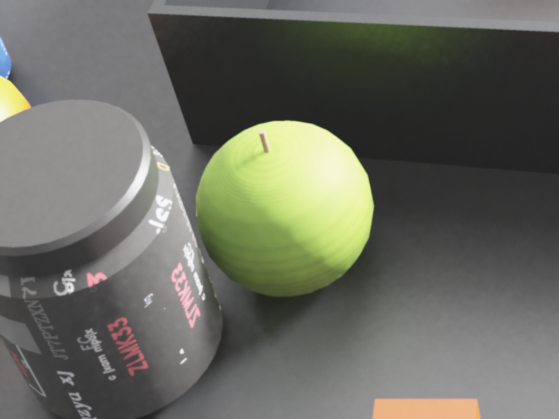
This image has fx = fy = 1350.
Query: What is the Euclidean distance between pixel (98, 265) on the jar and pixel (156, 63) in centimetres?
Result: approximately 22 cm
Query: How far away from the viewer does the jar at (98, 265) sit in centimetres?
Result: approximately 44.6 cm
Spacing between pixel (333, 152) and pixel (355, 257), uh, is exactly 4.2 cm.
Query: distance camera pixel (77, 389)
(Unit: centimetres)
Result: approximately 49.2 cm
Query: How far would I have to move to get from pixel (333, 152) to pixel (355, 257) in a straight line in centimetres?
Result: 4.2 cm
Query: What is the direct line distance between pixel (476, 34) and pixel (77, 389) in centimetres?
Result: approximately 19.9 cm
